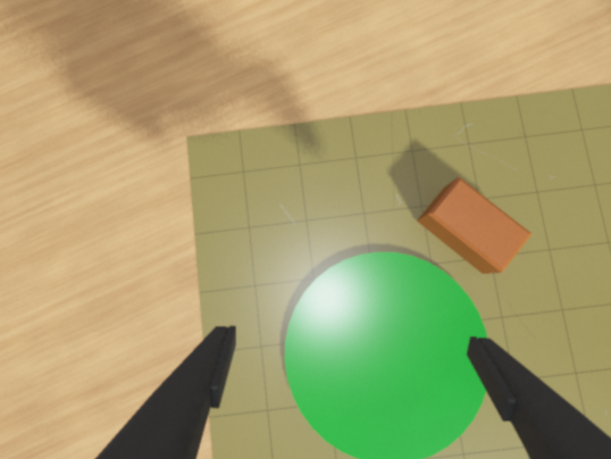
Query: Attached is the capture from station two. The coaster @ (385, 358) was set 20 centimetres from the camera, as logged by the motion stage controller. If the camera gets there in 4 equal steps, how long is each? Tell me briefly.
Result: That comes to 5 centimetres.
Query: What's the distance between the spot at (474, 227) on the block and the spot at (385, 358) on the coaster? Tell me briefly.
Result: It comes to 7.3 centimetres.
